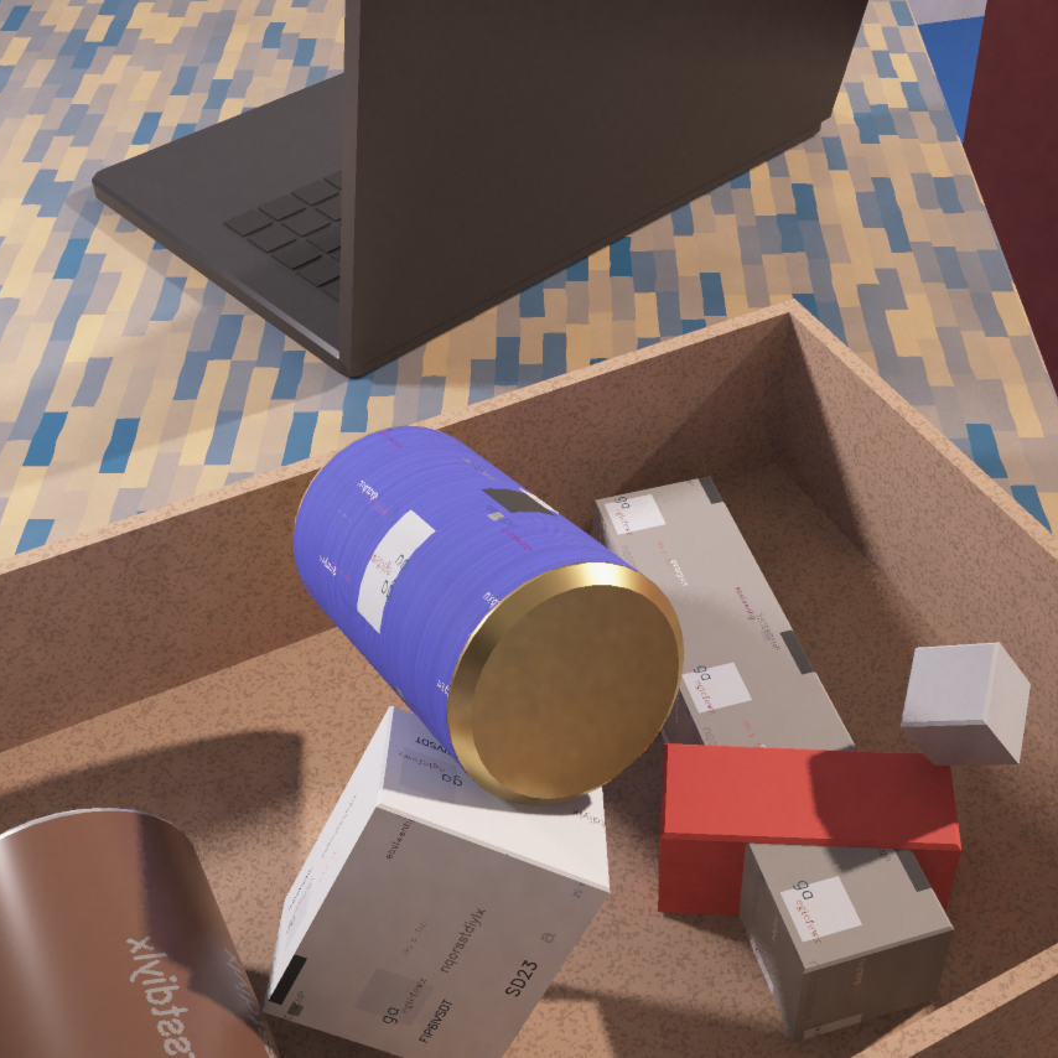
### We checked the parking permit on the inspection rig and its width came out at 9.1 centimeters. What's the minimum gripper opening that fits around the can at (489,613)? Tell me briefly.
Probably around 6.2 centimeters.

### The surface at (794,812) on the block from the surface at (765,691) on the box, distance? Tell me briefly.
About 4.6 centimeters, straight-line.

